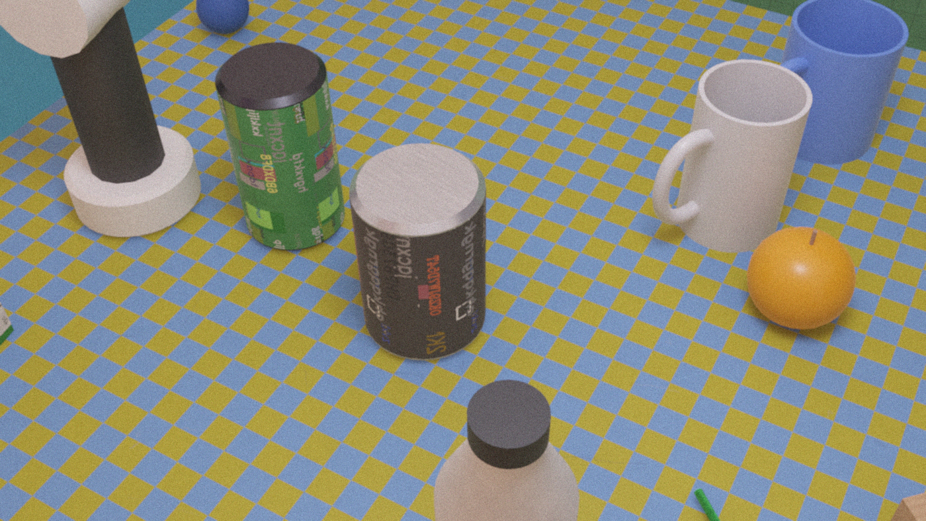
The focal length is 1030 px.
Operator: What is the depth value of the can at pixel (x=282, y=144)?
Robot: Around 60.7 cm
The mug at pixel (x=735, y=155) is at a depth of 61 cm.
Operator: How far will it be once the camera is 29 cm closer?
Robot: 32 cm
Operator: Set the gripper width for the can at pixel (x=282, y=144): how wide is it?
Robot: Around 6.4 cm
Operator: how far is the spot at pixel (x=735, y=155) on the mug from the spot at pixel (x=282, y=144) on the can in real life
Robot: Around 26.8 cm
